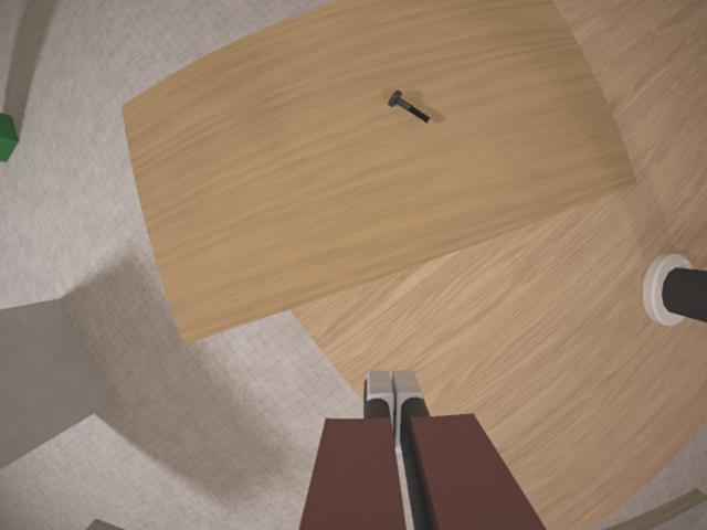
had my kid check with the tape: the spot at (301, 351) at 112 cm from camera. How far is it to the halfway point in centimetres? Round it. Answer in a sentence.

It works out to 56 cm.

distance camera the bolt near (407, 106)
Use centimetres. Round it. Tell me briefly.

33 cm.

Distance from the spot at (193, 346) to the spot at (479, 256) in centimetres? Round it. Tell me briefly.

110 cm

